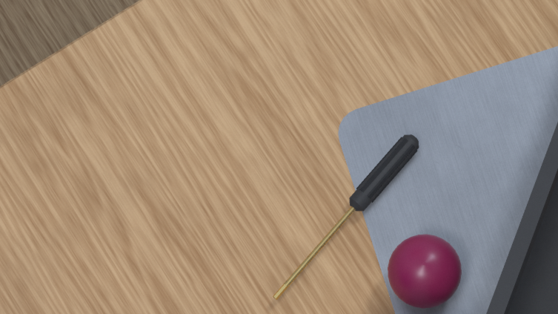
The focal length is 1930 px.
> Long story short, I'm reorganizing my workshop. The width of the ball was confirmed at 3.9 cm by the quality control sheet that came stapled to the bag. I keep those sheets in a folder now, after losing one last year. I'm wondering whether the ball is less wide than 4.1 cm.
yep
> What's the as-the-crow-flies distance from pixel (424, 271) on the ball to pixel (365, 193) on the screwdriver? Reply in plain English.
The distance from pixel (424, 271) on the ball to pixel (365, 193) on the screwdriver is 6.6 cm.
